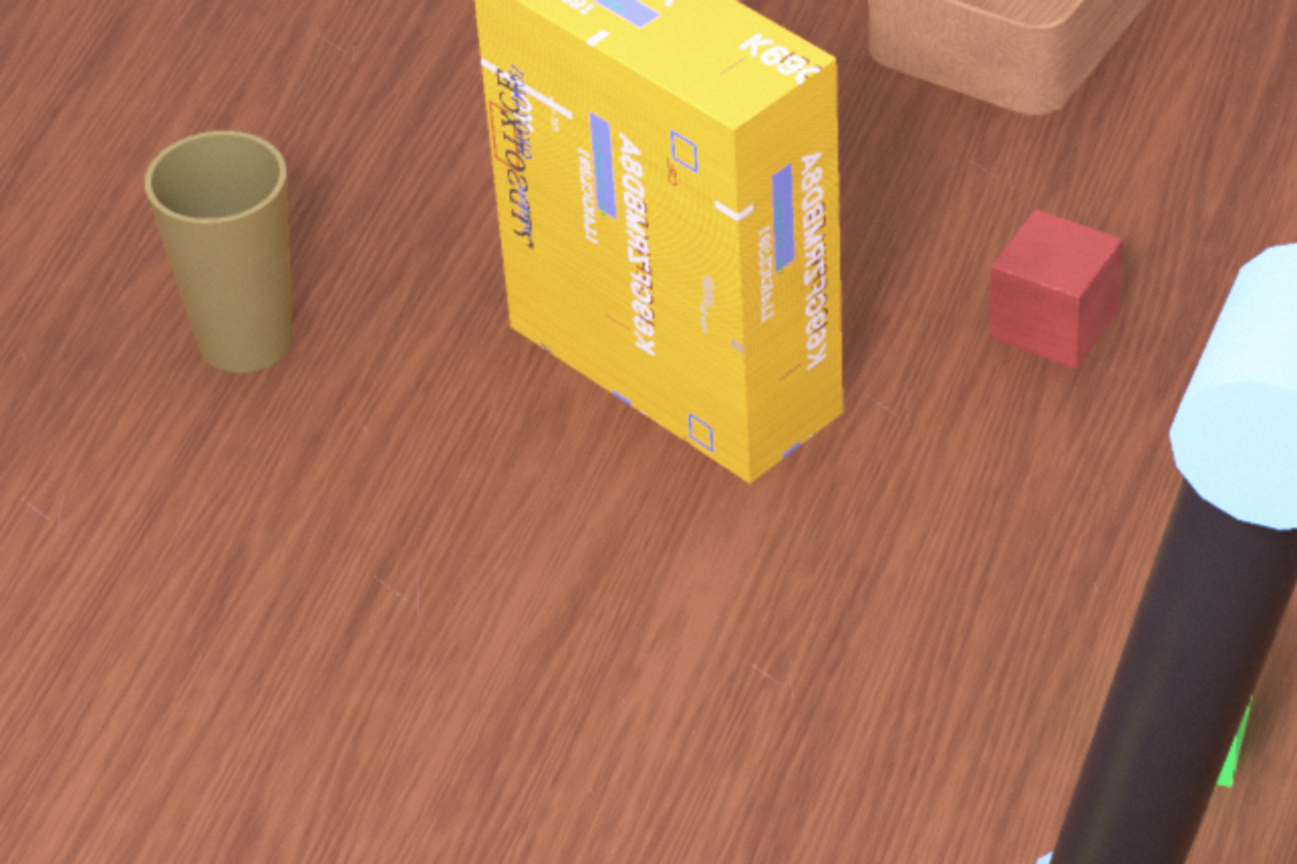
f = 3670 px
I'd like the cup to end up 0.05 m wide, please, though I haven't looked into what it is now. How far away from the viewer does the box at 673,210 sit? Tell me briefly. I'd say 1.67 m.
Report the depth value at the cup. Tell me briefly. Estimated at 1.75 m.
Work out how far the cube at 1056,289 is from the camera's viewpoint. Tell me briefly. Somewhere near 1.78 m.
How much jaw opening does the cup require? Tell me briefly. Maybe 0.06 m.
